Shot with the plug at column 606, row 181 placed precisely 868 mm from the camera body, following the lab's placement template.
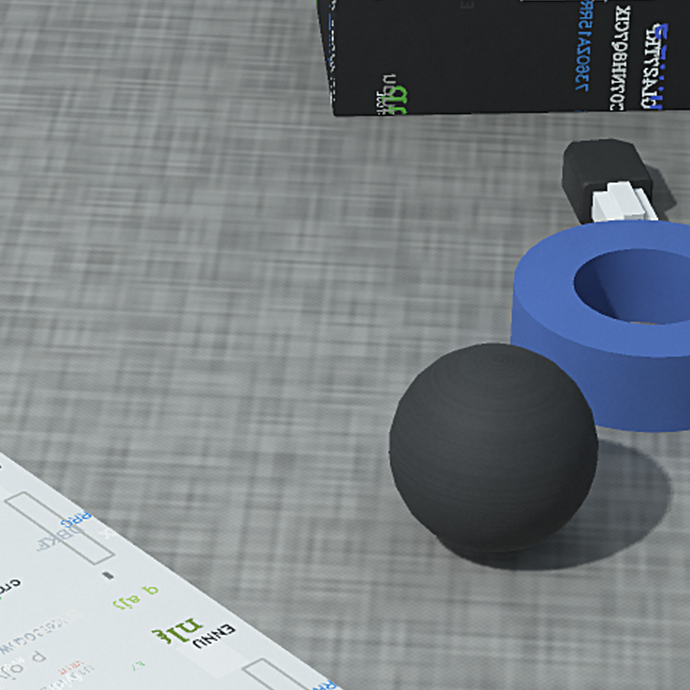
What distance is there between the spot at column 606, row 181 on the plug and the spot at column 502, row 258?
31 mm

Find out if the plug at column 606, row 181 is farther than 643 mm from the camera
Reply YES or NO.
YES

